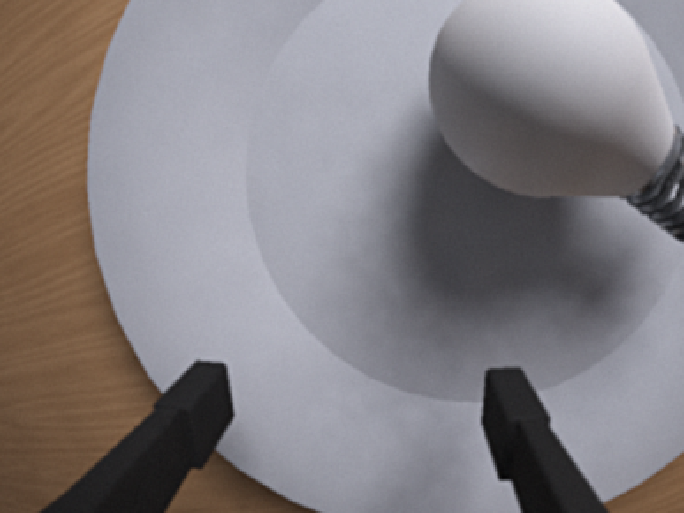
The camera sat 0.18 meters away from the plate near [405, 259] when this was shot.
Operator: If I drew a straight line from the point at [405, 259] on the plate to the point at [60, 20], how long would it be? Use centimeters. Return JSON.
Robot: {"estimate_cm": 22.5}
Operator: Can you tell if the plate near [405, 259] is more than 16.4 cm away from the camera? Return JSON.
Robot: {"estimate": true}
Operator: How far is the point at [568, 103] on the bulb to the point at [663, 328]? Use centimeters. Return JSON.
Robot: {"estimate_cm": 13.9}
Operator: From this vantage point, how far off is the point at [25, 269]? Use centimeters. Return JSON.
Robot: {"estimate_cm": 21.7}
